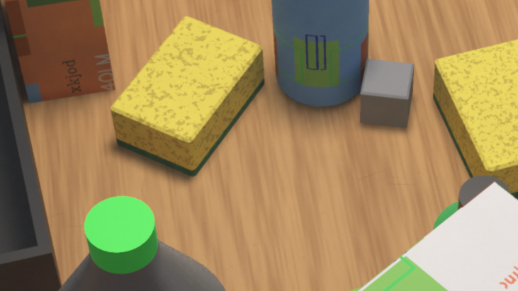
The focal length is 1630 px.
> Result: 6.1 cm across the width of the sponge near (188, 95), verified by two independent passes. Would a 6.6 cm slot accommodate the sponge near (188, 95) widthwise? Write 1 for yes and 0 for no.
1
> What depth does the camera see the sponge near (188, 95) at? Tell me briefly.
It's 92.4 cm away.
